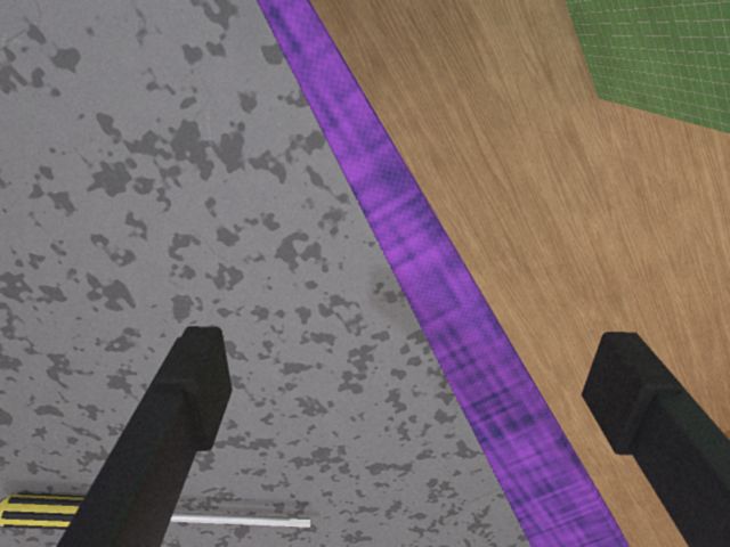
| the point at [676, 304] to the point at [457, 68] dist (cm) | 73.7 |
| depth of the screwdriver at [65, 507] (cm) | 20.7 |
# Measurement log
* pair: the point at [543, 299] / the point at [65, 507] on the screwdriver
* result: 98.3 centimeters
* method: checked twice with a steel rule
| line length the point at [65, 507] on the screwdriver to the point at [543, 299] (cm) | 98.3 |
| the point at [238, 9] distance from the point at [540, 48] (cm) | 79.9 |
